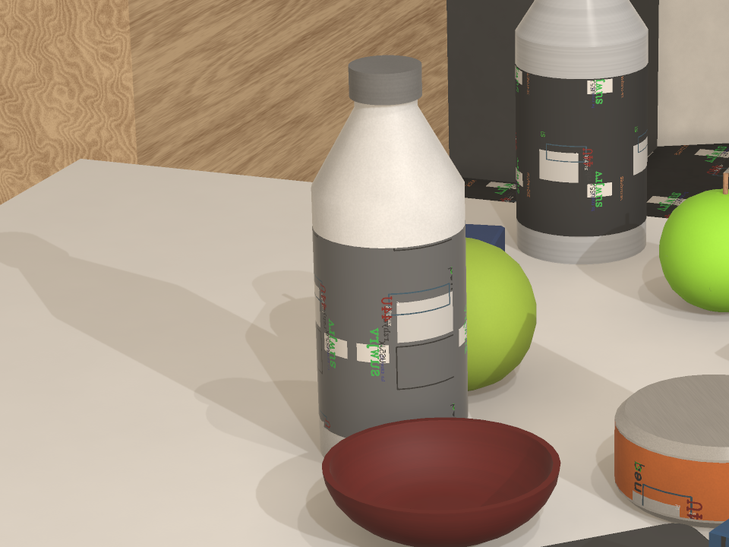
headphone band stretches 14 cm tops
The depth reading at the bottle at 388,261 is 105.2 cm.
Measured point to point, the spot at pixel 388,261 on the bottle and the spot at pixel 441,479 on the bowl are 9.3 cm apart.
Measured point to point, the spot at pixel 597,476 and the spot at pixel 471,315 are 9.9 cm apart.
